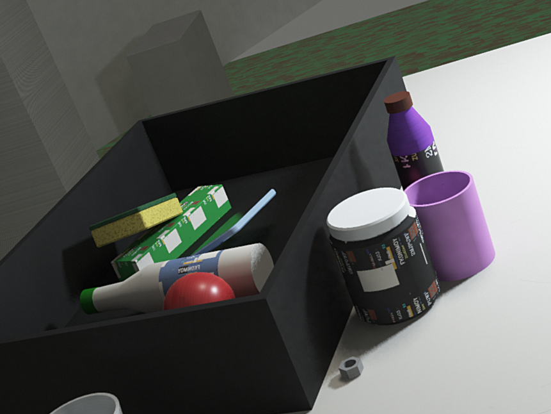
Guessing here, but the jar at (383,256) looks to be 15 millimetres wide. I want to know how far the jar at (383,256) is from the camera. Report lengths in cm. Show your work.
Physical size ≈ 8.5 cm
Endpoints: (341, 271), (425, 243)
Size in the image = √((425 - 341)² + (271 - 243)²) = 89 px
Focal length ≈ 1050 px
Distance = focal length × physical size / size in the image = 1050 × 8.5 / 89 = 100.3 cm
